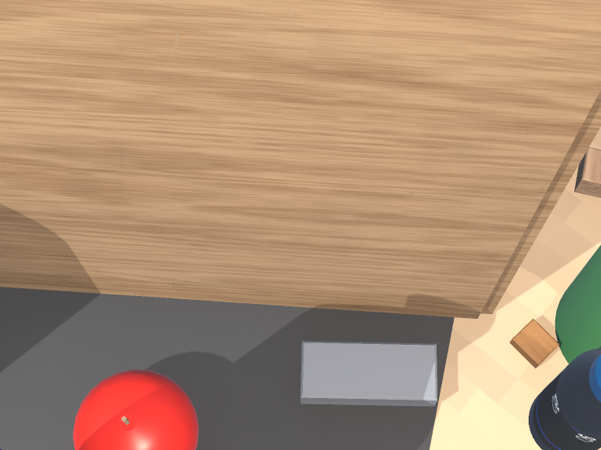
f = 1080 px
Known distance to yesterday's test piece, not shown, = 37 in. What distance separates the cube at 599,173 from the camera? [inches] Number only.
26
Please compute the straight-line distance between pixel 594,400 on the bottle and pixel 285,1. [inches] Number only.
11
